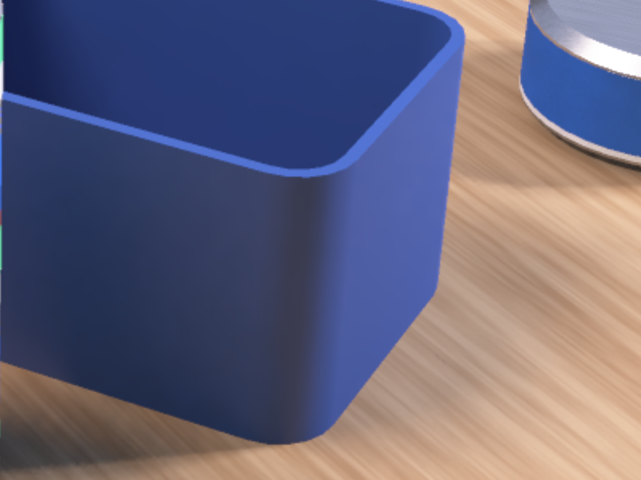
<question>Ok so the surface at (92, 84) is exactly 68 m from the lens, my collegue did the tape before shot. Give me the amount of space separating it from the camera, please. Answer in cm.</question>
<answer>68 m can't be right. It looks like about 68 centimetres.</answer>
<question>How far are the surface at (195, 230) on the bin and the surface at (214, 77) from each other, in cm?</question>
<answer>That's roughly 10.1 centimetres.</answer>
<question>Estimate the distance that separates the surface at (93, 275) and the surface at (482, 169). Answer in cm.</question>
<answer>roughly 15.8 centimetres</answer>
